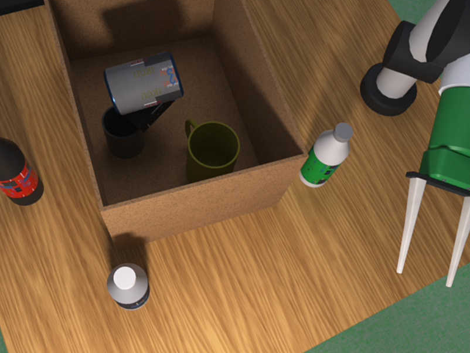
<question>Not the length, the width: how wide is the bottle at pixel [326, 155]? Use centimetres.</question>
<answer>Roughly 5.6 centimetres</answer>
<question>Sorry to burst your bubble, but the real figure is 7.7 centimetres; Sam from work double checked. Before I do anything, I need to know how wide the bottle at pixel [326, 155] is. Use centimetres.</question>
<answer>7.7 centimetres</answer>
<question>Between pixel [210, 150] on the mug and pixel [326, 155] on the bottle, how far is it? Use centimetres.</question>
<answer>Roughly 31.3 centimetres</answer>
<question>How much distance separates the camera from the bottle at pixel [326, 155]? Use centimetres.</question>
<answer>Roughly 108.2 centimetres</answer>
